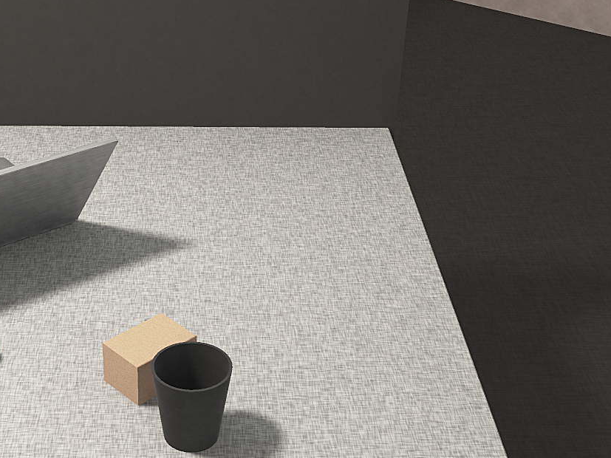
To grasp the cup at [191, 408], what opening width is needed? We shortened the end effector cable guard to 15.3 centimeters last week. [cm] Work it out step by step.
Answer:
Distance from the camera ≈ 113.5 cm
Edges: (155, 389), (224, 403)
Span in the image = √((224 - 155)² + (403 - 389)²) = 70 px
Focal length ≈ 1100 px
Real span = distance from the camera × span in the image / focal length = 113.5 × 70 / 1100 = 7.2 cm
